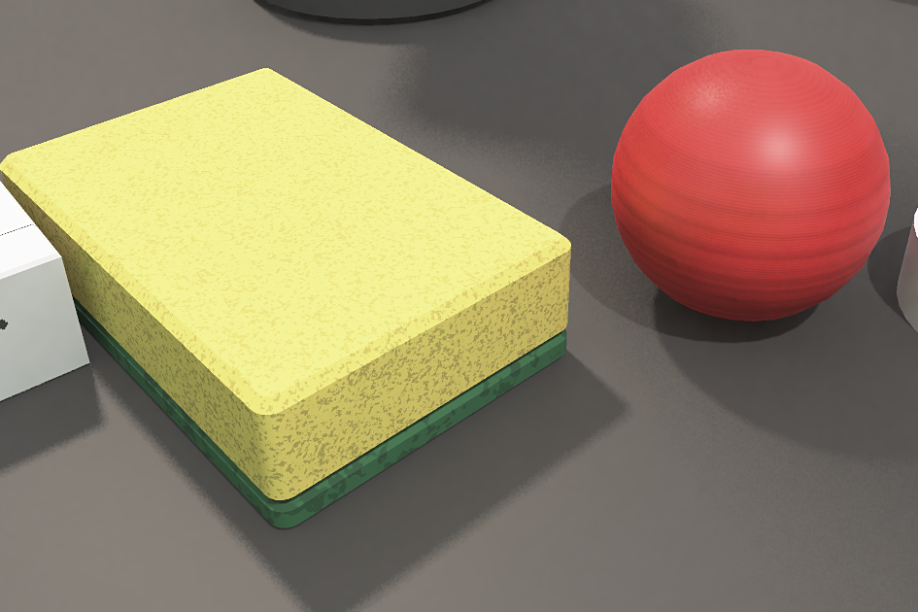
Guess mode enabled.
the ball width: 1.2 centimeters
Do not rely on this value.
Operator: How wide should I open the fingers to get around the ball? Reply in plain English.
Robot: Approximately 5.5 centimeters.
